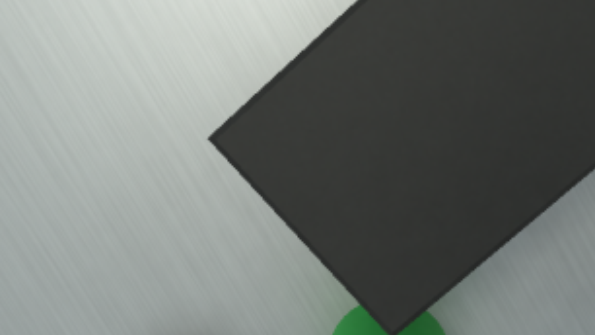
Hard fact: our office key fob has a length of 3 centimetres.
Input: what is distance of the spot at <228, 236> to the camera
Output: 21 centimetres
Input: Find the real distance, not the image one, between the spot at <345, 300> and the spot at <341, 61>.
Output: 8 centimetres
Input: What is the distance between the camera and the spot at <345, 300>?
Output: 21 centimetres
